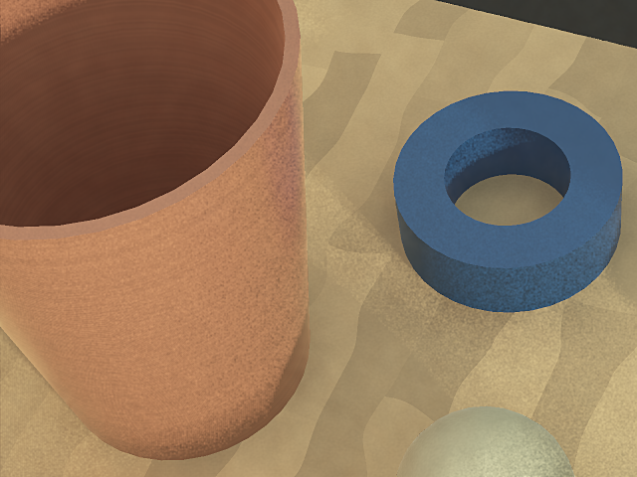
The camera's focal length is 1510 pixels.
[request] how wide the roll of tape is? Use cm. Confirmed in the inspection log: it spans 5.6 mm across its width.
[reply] I think there's been a mix-up: it looks like 5.6 centimetres, not 5.6 mm.
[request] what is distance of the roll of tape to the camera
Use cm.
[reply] Approximately 36.7 centimetres.
